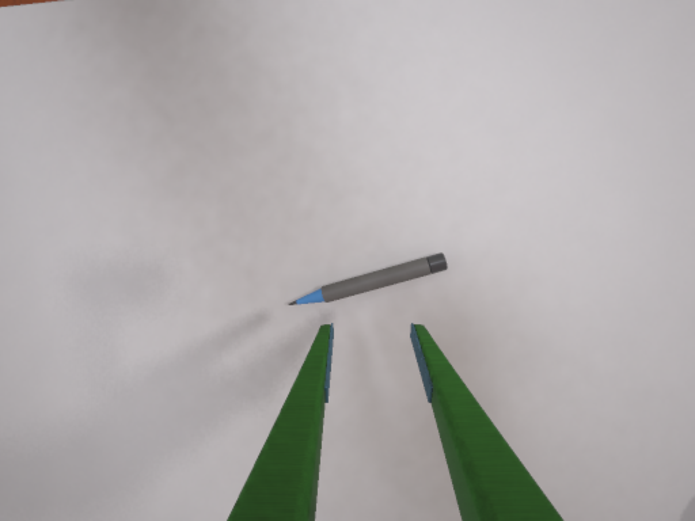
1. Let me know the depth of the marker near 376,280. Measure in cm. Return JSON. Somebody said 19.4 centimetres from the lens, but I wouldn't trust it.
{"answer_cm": 22.7}
